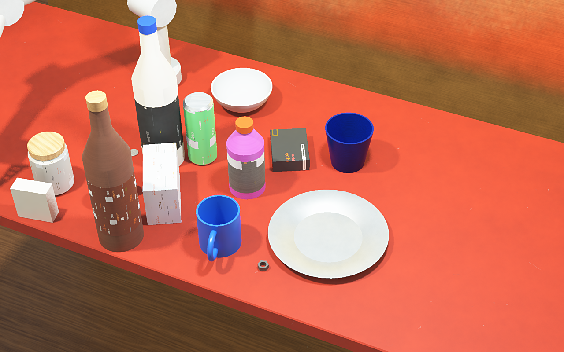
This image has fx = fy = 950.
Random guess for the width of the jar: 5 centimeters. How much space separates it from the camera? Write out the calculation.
True size ~ 6.6 cm
Edge pixels: (31, 168), (69, 158)
Size in pixels = sqrt((69 - 31)**2 + (168 - 158)**2) = 39 px
Depth = focal length * true size / size in pixels = 950 * 6.6 / 39 = 160.8 cm
